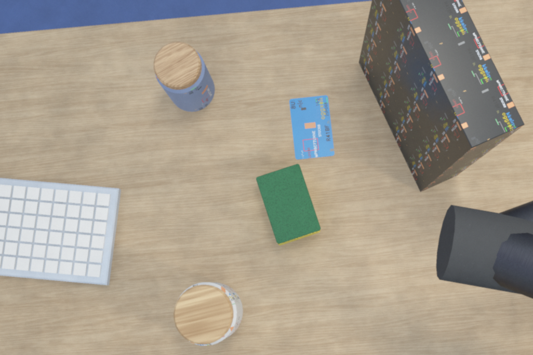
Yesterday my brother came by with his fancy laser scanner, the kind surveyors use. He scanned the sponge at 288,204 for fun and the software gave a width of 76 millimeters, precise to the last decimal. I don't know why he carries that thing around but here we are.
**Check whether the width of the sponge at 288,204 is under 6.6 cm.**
nope

